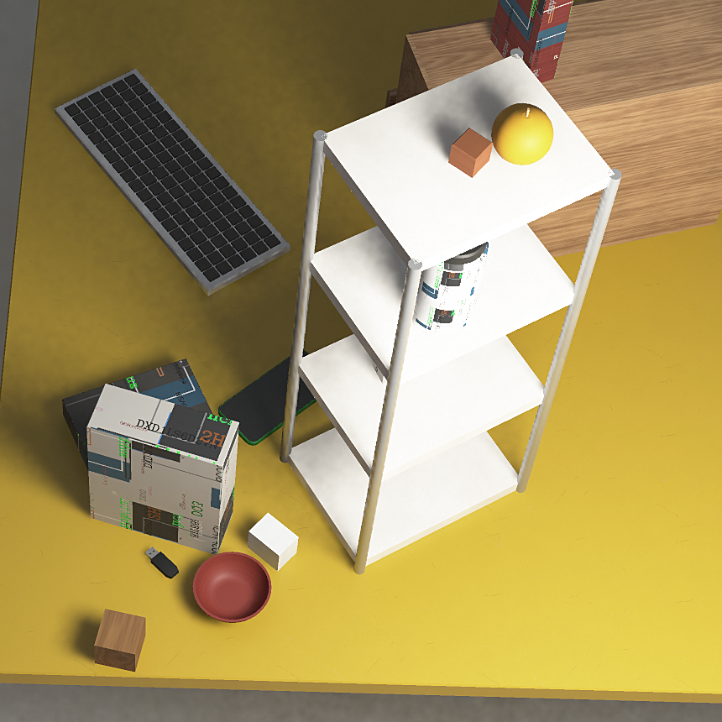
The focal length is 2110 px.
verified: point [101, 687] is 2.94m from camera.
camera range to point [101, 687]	2.94m
